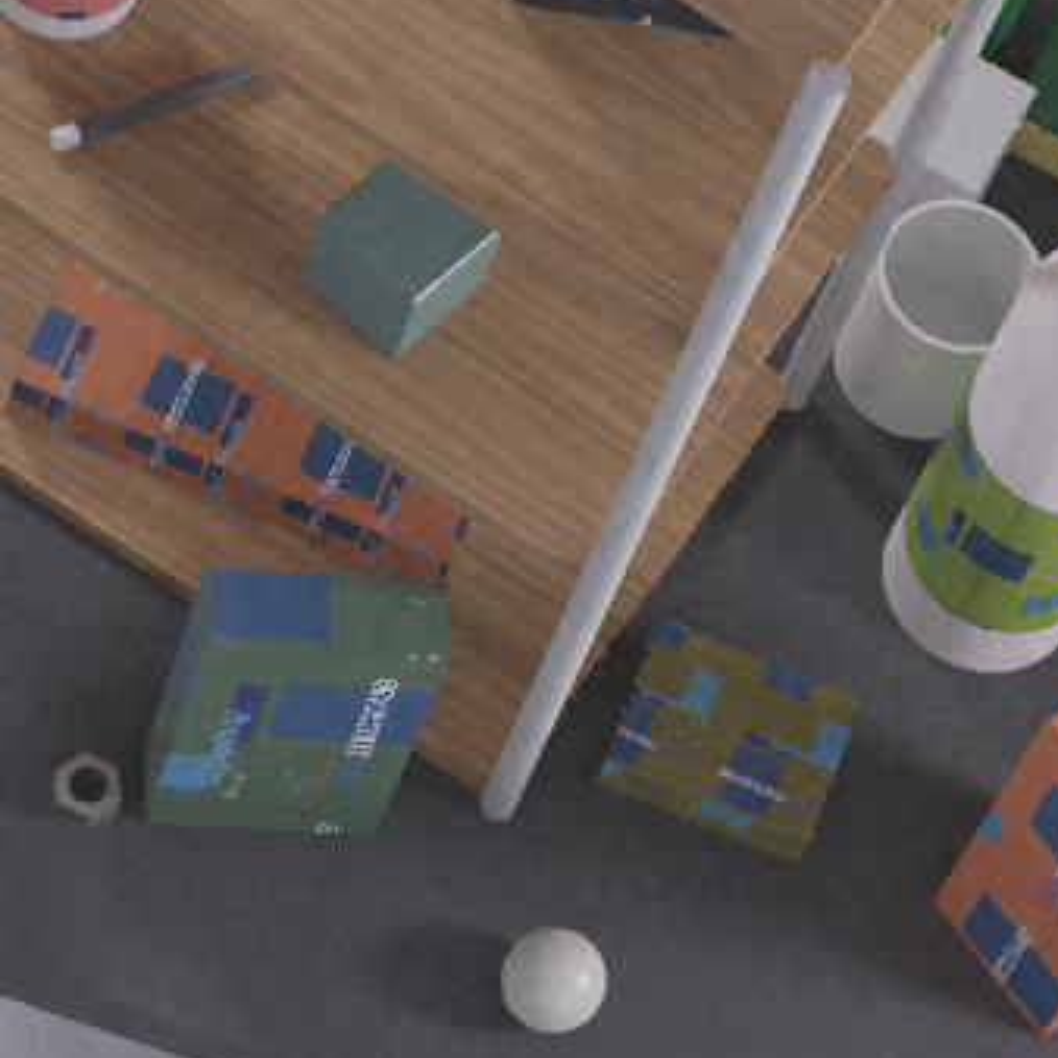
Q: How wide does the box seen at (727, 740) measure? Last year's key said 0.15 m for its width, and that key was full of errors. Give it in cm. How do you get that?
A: Distance from the camera: about 284.7 cm
Edge pixels: (626, 699), (829, 781)
Span in the image = sqrt((829 - 626)^2 + (781 - 699)^2) = 219 px
Focal length: about 6830 px
True span = distance from the camera * span in the image / focal length = 284.7 * 219 / 6830 = 9.1 cm
